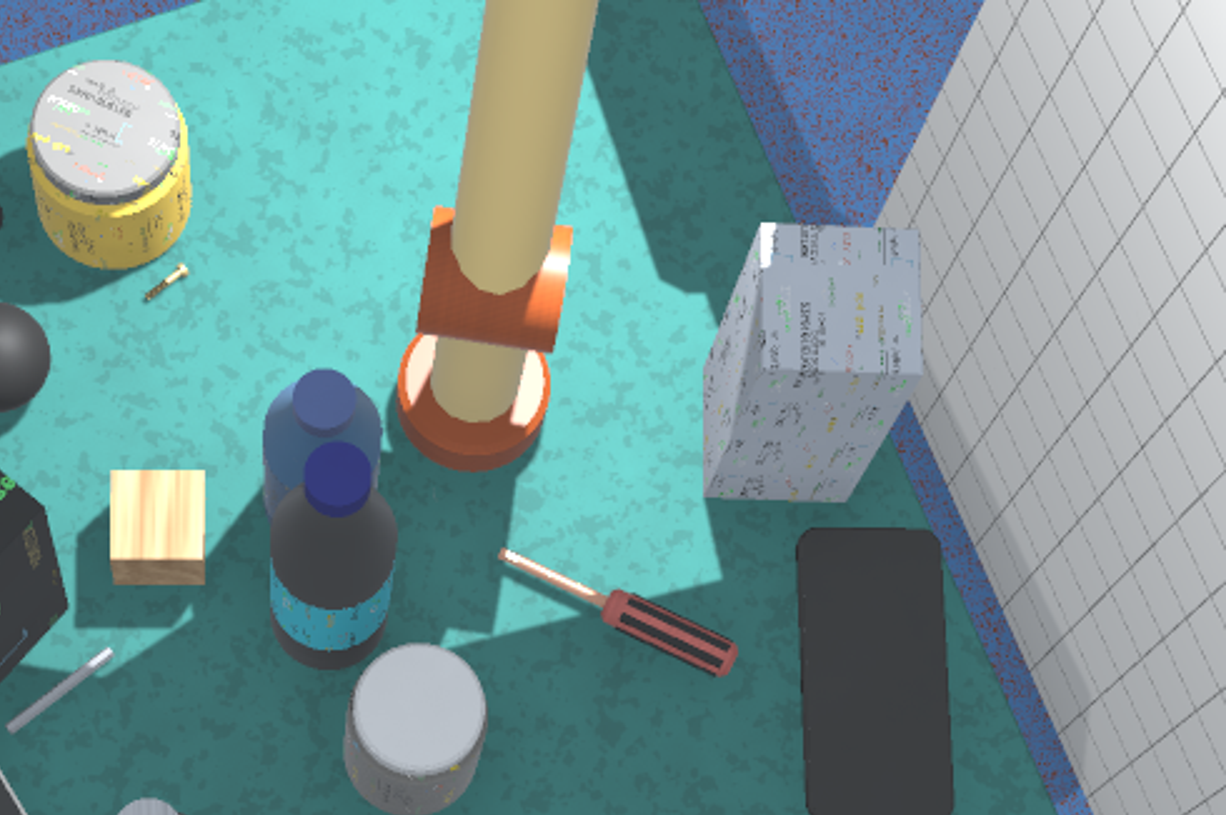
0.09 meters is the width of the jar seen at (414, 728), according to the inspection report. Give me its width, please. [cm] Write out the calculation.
Physical size = 9.0 cm (from the question)
No estimate is needed, so the answer is 9.0 cm.
